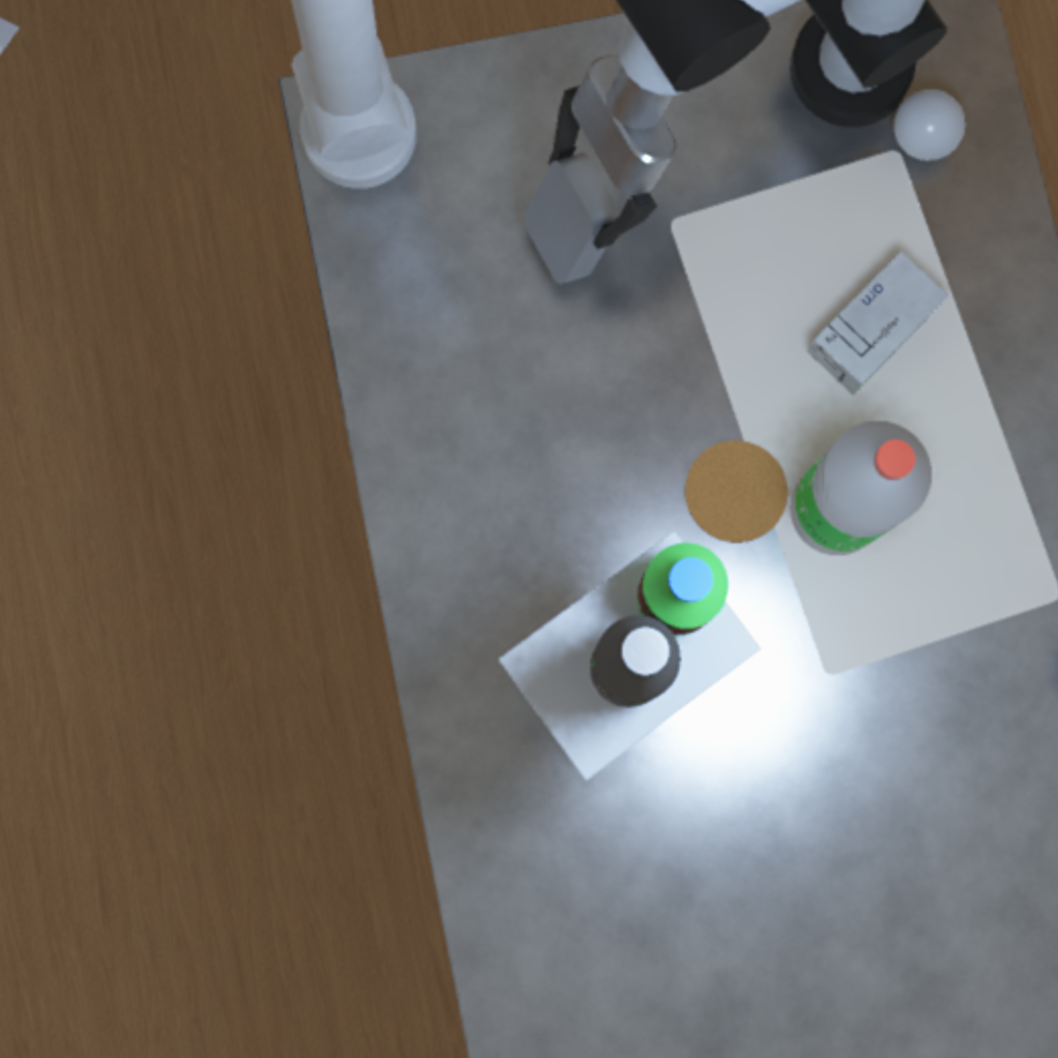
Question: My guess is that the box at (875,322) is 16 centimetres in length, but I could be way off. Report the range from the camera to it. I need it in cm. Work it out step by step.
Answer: Physical size ≈ 12.6 cm
Opposite edges: (829, 370), (924, 275)
Size in pixels = √((924 − 829)² + (370 − 275)²) = 134 px
Focal length ≈ 1980 px
Depth = focal length × physical size / size in pixels = 1980 × 12.6 / 134 = 186.2 cm
